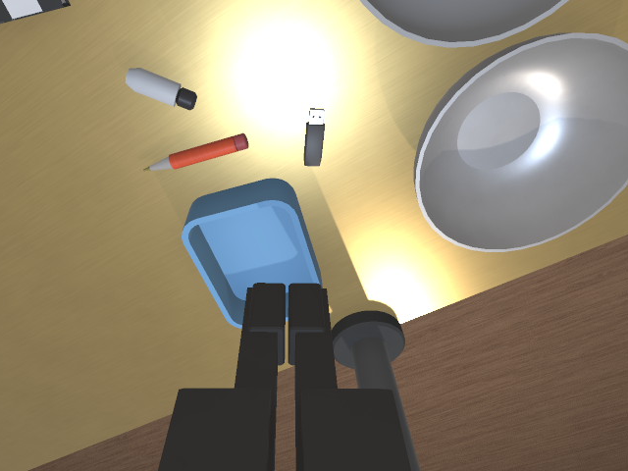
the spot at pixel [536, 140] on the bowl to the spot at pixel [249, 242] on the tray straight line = 11 inches
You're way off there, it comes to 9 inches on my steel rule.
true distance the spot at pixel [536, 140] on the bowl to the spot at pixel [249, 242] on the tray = 9 inches
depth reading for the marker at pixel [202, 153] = 11 inches
